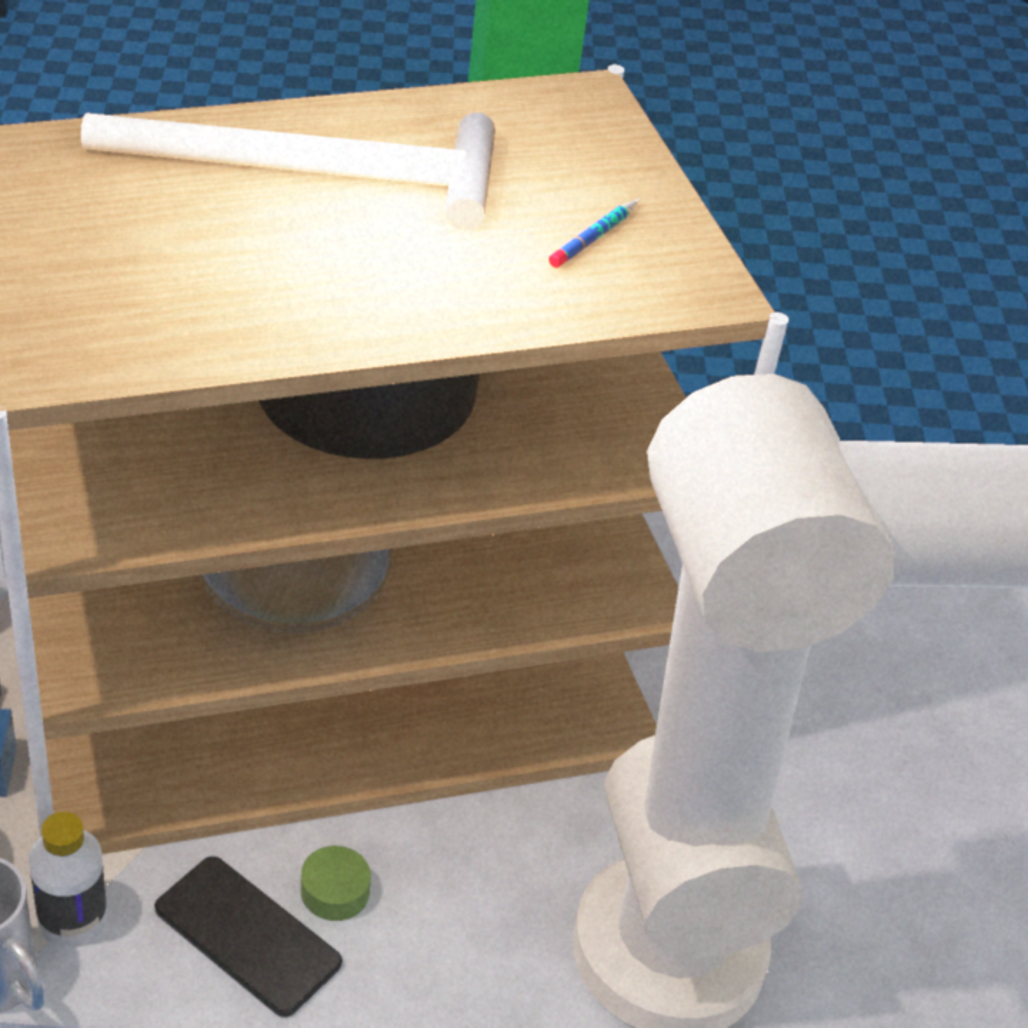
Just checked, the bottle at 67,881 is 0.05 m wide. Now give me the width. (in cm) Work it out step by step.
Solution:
Real size = 5.0 cm (given)
Answer: 5.0 cm
